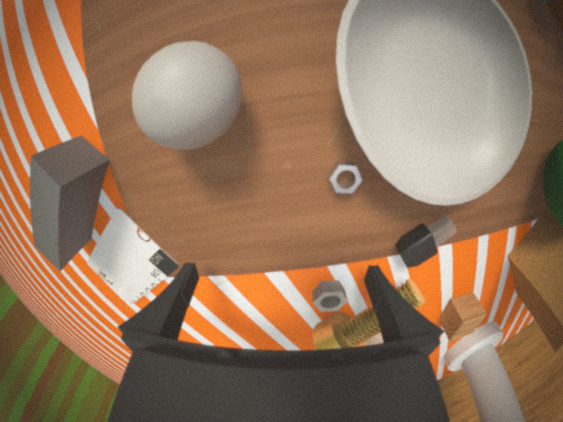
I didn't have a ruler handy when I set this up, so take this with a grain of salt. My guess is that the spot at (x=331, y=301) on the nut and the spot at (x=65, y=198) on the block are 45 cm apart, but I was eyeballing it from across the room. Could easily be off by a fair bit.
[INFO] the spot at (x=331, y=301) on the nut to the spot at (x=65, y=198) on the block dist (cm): 16.4
